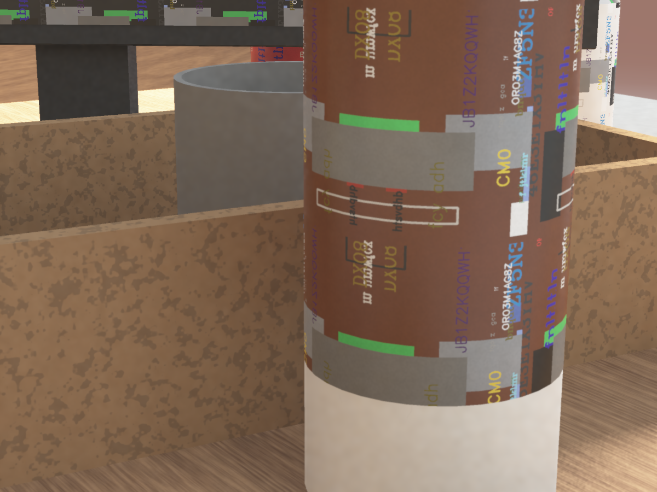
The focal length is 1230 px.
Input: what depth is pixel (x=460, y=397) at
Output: 32.5 cm.
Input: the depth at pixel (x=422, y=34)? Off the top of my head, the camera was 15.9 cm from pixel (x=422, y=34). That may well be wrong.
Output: 30 cm.
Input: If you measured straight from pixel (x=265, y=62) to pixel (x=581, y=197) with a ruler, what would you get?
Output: 14.7 cm.
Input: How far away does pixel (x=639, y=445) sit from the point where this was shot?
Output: 39.7 cm.
